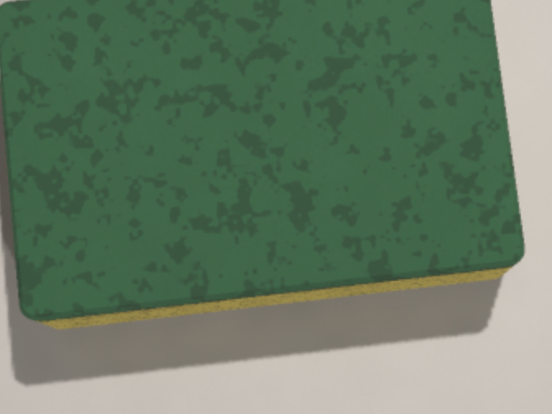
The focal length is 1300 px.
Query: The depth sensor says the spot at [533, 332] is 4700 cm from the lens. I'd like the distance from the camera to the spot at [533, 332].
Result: 4700 cm can't be right. It looks like about 29.5 cm.
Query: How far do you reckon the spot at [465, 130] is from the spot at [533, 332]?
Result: Around 5.3 cm.
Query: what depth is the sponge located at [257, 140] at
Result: Around 27.4 cm.
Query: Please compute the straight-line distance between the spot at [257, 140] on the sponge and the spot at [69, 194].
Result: Around 4.1 cm.
